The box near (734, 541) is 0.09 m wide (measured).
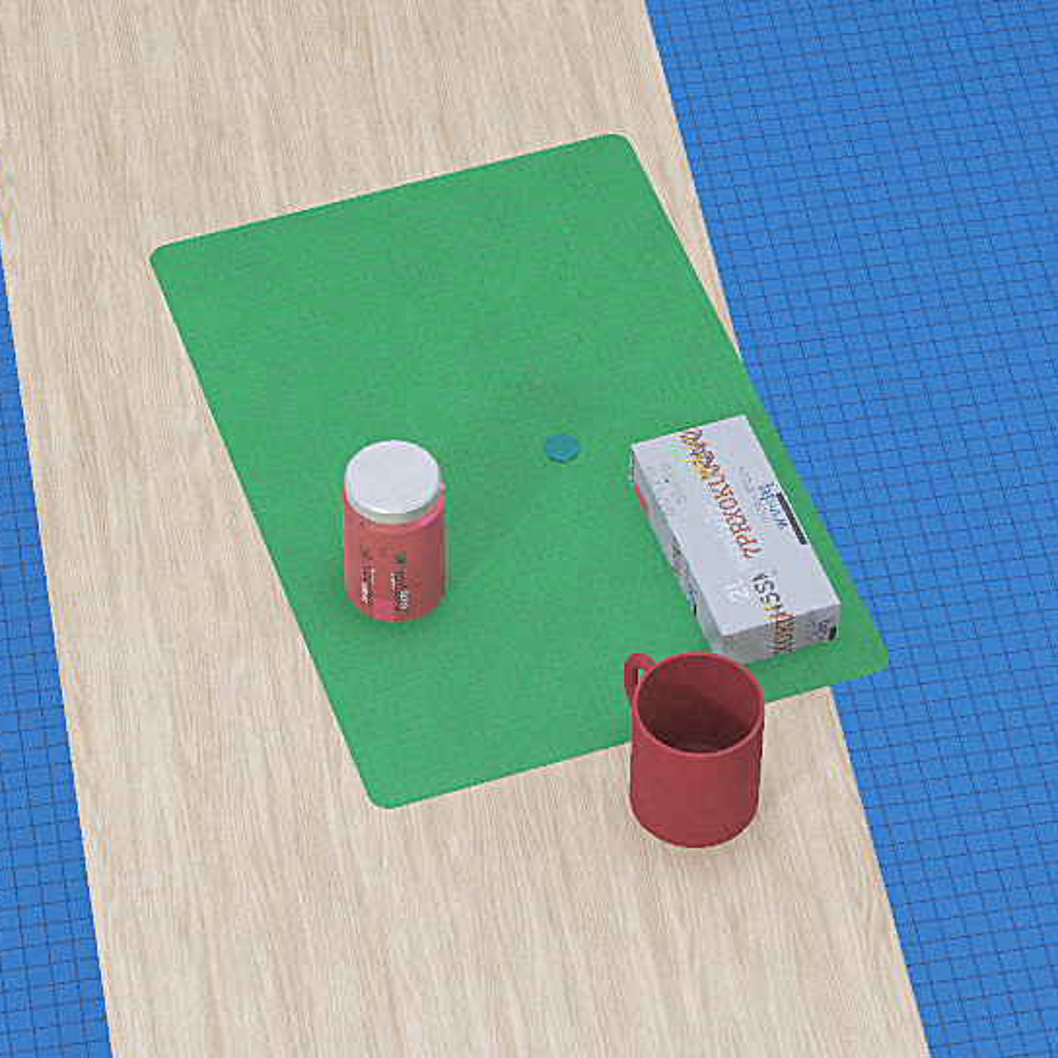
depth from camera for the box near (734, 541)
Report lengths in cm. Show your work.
True span = 9.0 cm (given)
Edge pixels: (673, 570), (792, 513)
Apparent span = √((792 − 673)² + (570 − 513)²) = 132 px
Focal length ≈ 4570 px
Distance from the camera = focal length × true span ÷ apparent span = 4570 × 9.0 ÷ 132 = 311.6 cm
